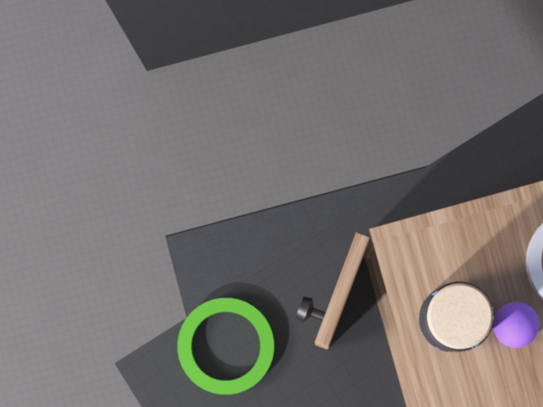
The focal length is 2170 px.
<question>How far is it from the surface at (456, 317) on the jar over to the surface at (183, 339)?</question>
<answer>I get 0.53 m.</answer>
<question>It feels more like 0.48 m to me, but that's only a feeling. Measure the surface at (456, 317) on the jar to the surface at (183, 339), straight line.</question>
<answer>The distance is about 0.53 m.</answer>
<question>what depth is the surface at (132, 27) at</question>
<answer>2.92 m from the camera.</answer>
